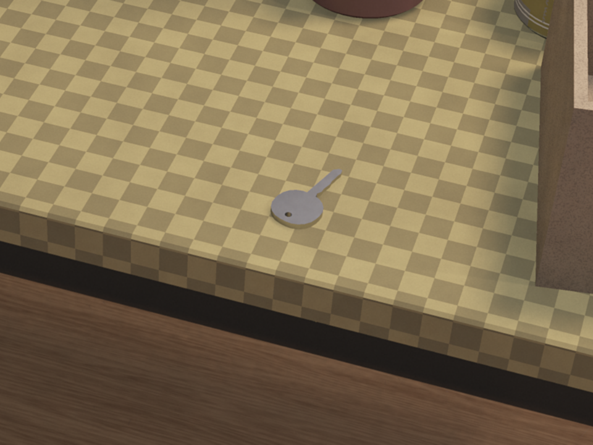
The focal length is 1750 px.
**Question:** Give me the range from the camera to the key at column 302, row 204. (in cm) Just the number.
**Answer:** 96.6

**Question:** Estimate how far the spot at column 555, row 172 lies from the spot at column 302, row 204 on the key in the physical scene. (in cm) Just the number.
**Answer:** 14.5

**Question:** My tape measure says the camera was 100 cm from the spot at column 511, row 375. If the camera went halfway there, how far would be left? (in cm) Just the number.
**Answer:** 50

